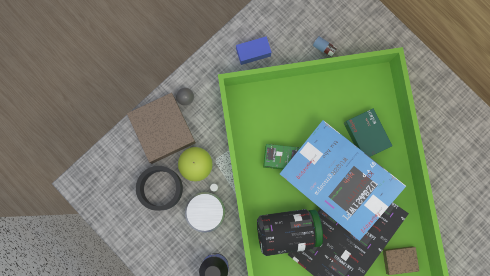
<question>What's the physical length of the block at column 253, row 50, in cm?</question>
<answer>7.2 cm</answer>
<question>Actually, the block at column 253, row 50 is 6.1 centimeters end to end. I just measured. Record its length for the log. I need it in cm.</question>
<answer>6.1 cm</answer>
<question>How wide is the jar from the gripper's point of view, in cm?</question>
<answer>6.7 cm</answer>
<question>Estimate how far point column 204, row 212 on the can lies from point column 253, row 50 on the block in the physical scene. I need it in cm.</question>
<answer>31.4 cm</answer>
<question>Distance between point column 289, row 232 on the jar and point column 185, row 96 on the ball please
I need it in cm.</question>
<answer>31.3 cm</answer>
